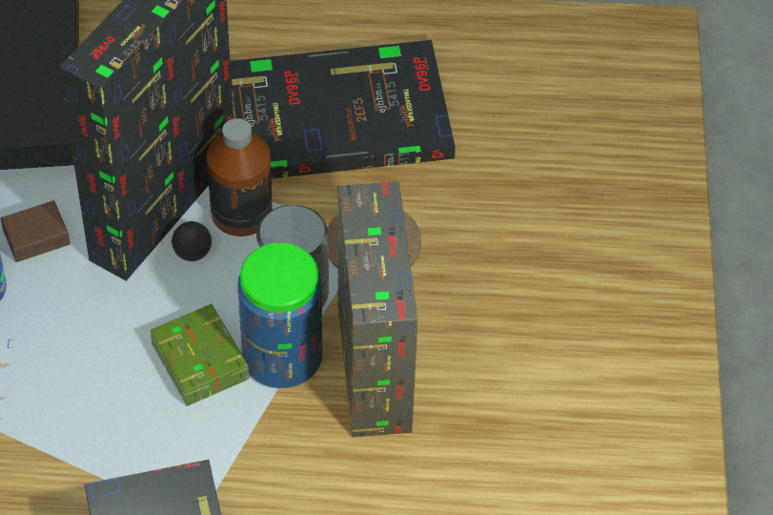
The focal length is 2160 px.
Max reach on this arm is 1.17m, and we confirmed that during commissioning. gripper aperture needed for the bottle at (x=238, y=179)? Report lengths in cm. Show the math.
Distance from the camera ≈ 227.6 cm
Endpoints: (207, 178), (271, 176)
Size in pixels = √((271 − 207)² + (178 − 176)²) = 64 px
Real size = distance from the camera × size in pixels ÷ focal length = 227.6 × 64 ÷ 2160 = 6.7 cm
